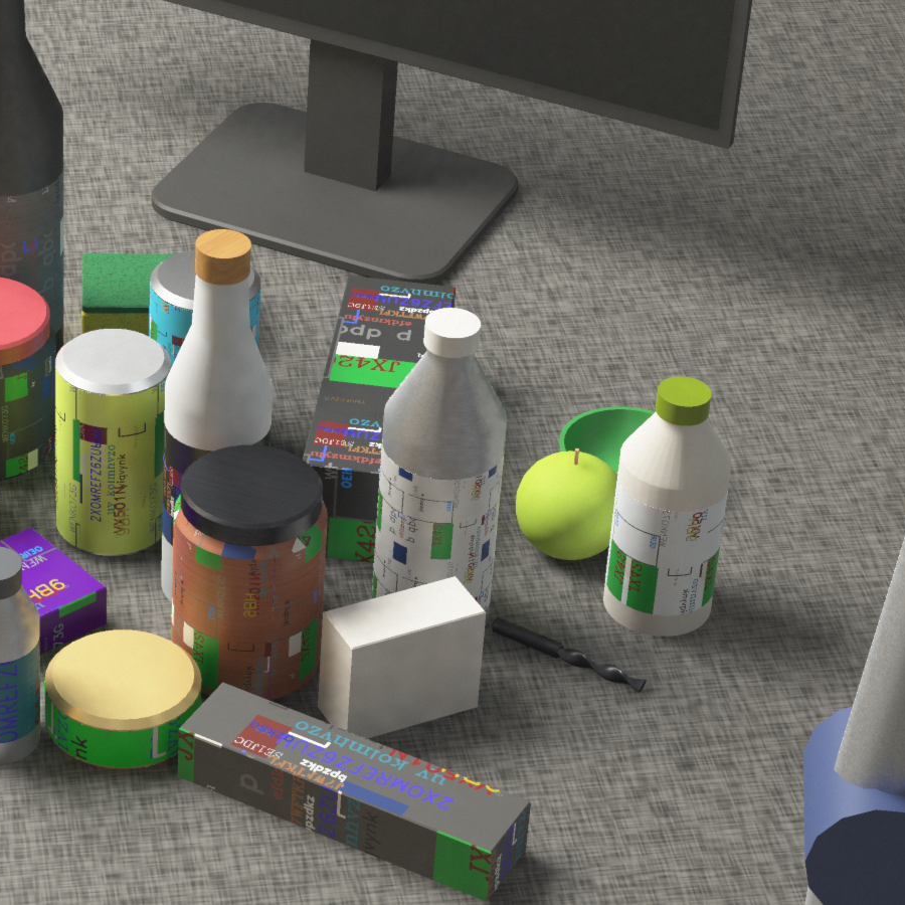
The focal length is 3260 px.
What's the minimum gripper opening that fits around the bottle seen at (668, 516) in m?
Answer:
0.06 m
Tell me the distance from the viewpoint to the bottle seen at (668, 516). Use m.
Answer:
1.82 m
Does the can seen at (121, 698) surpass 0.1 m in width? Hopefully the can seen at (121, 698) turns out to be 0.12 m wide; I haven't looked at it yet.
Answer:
No
